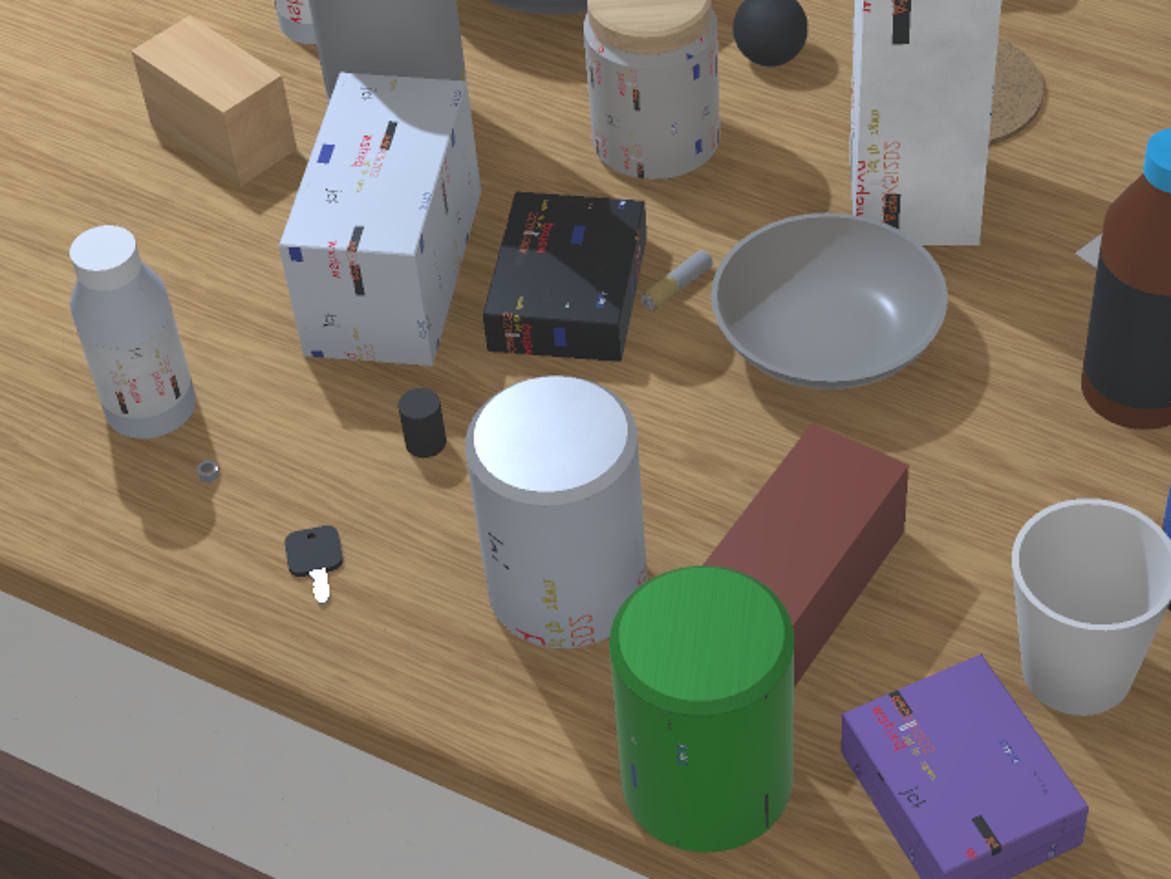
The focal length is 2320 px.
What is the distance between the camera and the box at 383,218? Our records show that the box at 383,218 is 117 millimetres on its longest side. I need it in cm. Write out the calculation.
Actual size = 11.7 cm, as given
Edge pixels: (341, 357), (419, 79)
Size in pixels = √((419 − 341)² + (357 − 79)²) = 289 px
Distance = focal length × actual size ÷ size in pixels = 2320 × 11.7 ÷ 289 = 93.9 cm
